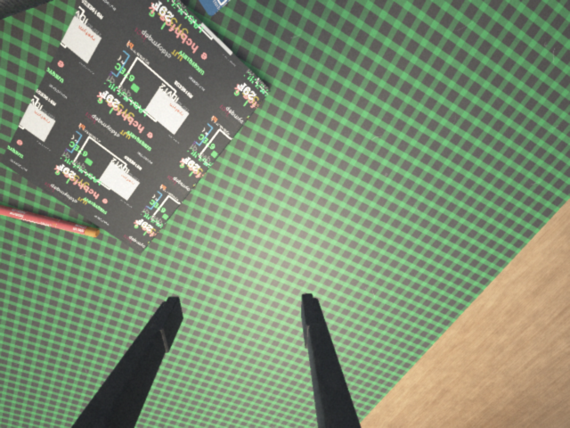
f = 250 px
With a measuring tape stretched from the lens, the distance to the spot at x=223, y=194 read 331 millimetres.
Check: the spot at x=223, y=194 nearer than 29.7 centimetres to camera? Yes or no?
No.

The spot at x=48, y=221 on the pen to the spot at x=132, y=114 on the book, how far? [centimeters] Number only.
19.1

